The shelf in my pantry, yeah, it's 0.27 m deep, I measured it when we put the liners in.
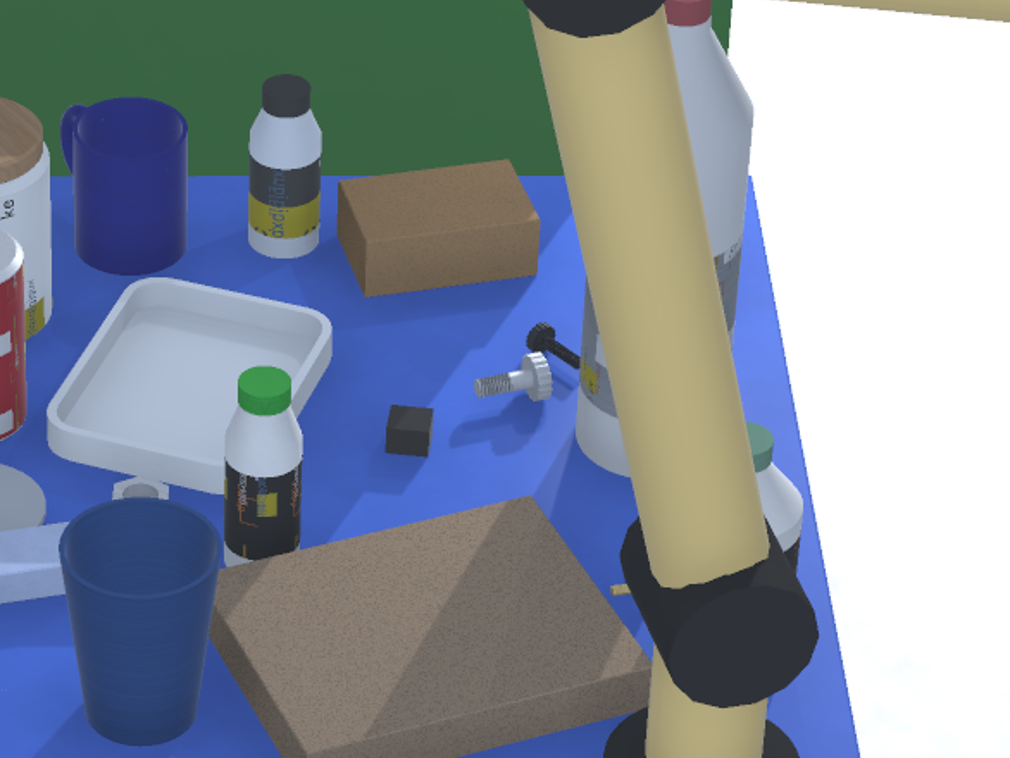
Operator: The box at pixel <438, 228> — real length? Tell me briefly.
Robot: Roughly 0.12 m at its longest.
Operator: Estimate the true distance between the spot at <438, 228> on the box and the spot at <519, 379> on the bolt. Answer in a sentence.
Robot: I'd say 0.13 m.
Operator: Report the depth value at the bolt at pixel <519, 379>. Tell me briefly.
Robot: Approximately 2.77 m.
